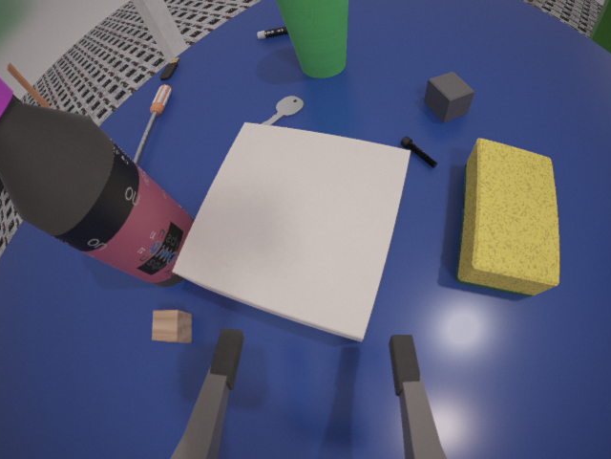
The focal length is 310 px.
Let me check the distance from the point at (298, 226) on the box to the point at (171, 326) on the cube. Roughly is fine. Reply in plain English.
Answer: Just about 11 cm.
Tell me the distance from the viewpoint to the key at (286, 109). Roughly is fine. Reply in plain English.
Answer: It's 28 cm away.
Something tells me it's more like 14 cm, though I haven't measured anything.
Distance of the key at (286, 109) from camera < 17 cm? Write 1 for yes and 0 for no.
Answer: 0
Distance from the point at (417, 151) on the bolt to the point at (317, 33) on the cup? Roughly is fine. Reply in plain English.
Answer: roughly 14 cm
